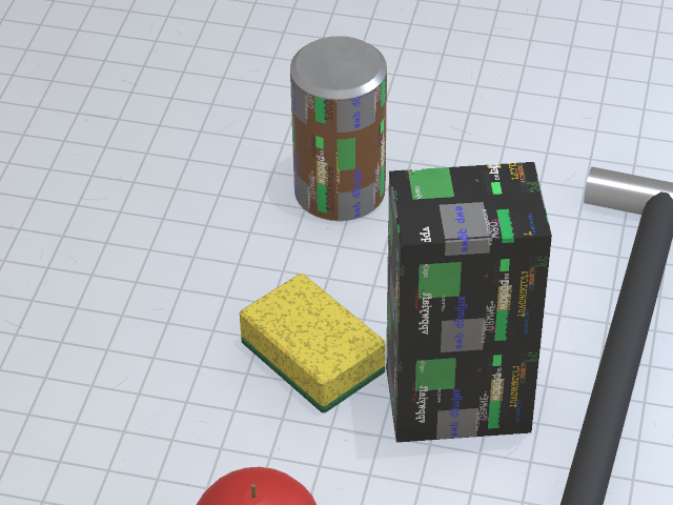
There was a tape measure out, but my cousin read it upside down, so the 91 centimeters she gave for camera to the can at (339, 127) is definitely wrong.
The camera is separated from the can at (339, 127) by 125 centimeters.
